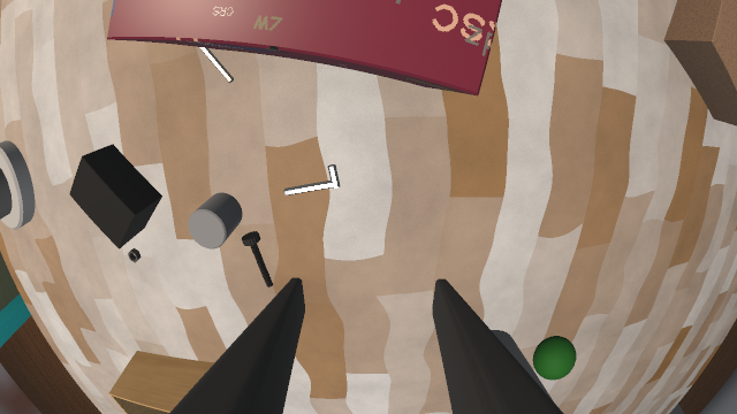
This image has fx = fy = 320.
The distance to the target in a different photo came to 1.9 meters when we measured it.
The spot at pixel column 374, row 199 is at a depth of 0.193 meters.
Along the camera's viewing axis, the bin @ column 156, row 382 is 0.224 meters out.
